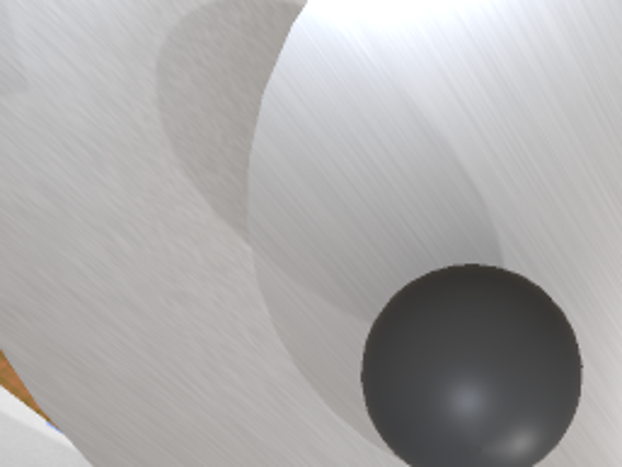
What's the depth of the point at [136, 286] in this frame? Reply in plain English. The point at [136, 286] is at a depth of 14.7 centimetres.
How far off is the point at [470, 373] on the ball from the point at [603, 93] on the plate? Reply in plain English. From the point at [603, 93] on the plate to the point at [470, 373] on the ball it is 5.7 centimetres.
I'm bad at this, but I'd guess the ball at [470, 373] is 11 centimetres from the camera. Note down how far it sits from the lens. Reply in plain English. Relative to the camera, the ball at [470, 373] sits at a depth of 10.4 centimetres.
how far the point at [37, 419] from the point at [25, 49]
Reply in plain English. From the point at [37, 419] to the point at [25, 49] it is 10 centimetres.
